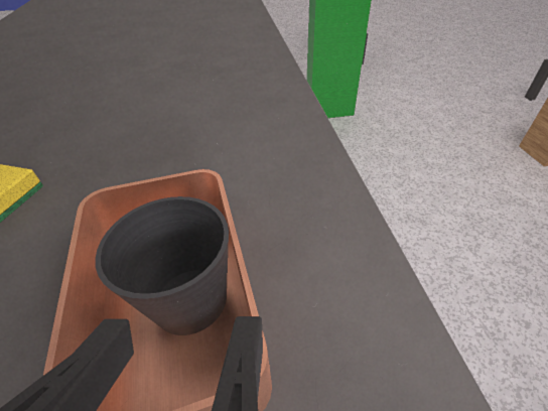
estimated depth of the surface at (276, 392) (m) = 0.215
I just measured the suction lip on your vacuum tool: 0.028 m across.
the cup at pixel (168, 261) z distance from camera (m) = 0.263
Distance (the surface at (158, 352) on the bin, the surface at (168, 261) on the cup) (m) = 0.066
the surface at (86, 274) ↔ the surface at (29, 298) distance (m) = 0.073
